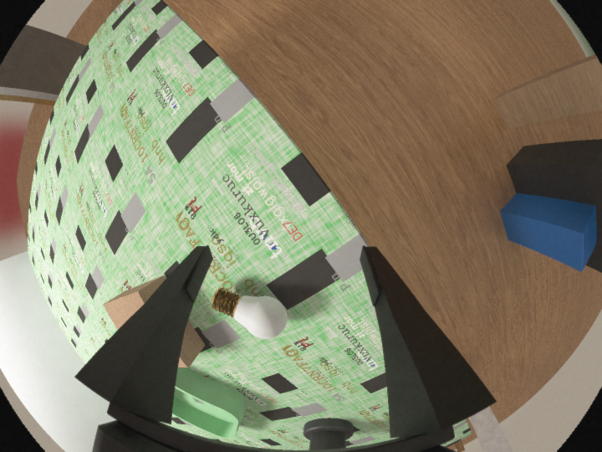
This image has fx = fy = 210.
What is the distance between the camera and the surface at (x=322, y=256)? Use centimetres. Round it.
About 20 cm
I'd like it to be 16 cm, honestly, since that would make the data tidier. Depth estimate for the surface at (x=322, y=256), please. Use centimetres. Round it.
About 20 cm
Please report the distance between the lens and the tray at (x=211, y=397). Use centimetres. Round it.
About 23 cm
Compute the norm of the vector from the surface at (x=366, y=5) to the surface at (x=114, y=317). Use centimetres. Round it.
About 146 cm
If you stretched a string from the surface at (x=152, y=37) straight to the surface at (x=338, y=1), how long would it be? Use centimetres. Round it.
About 108 cm
